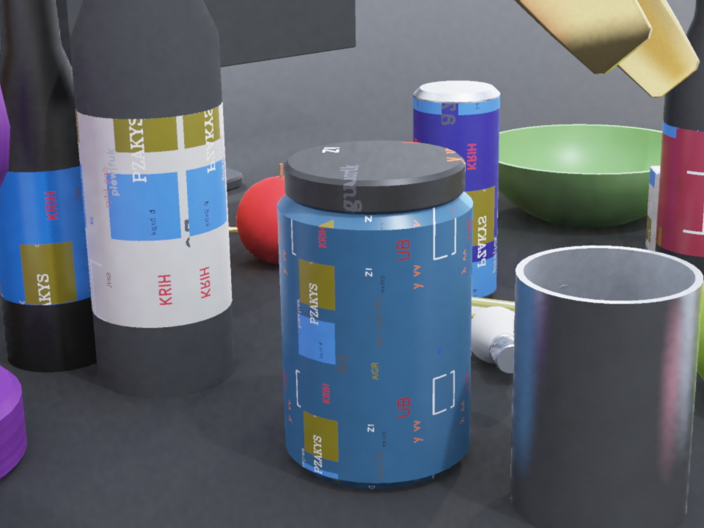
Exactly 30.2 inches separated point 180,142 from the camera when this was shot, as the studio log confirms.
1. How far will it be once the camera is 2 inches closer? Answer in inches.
28.2
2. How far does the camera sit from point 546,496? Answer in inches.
25.3
